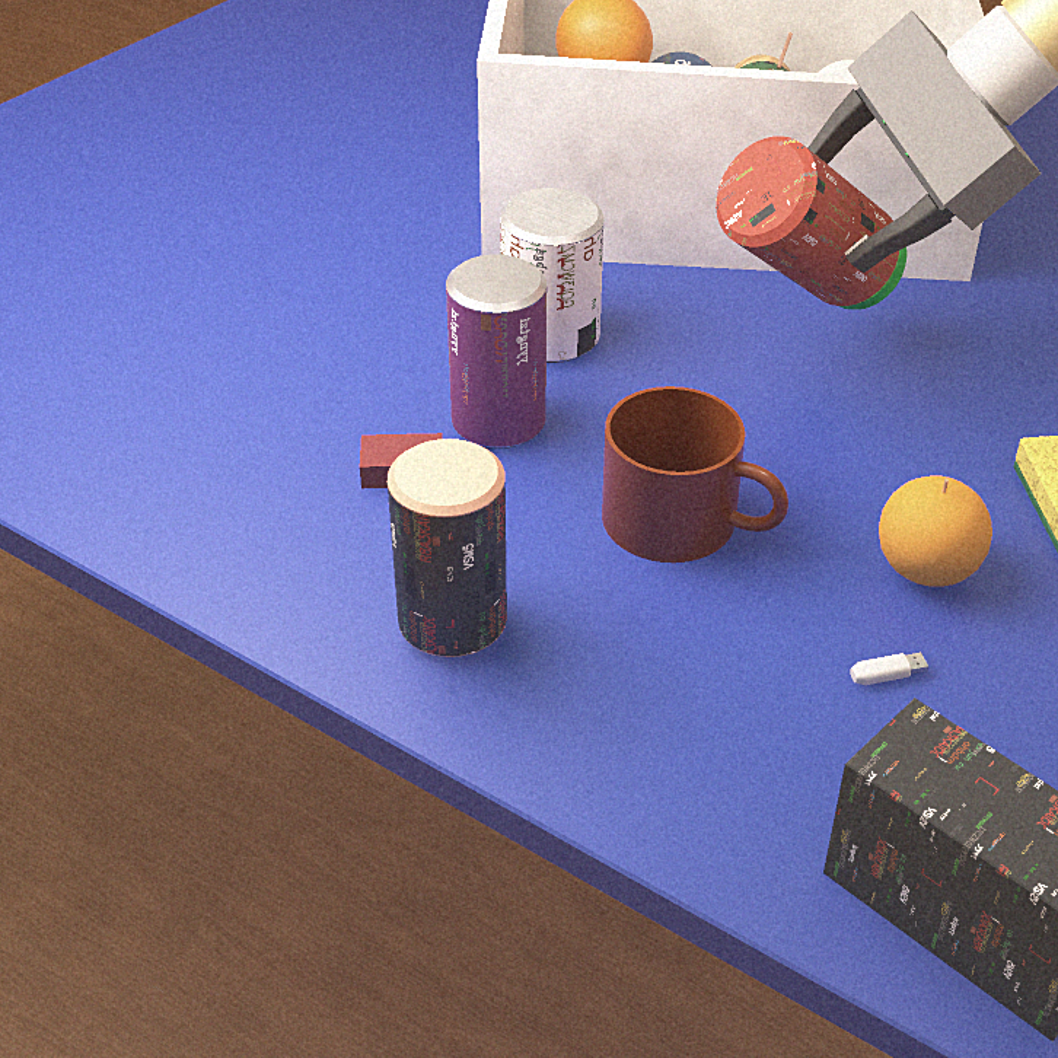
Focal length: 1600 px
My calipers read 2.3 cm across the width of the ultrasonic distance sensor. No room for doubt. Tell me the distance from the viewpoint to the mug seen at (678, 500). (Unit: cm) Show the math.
Physical size ≈ 10.7 cm
Edge pixels: (604, 474), (773, 474)
Size in the image = 773 − 604 = 169 px
Depth = focal length × physical size ÷ size in the image = 1600 × 10.7 ÷ 169 = 101.3 cm
